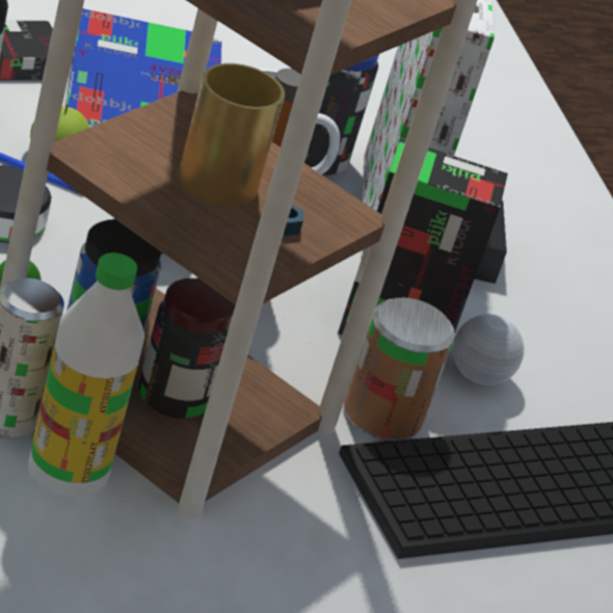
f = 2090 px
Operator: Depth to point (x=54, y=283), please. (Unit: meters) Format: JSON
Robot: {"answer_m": 1.92}
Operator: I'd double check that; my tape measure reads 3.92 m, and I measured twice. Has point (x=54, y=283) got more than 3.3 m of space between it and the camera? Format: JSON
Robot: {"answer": true}
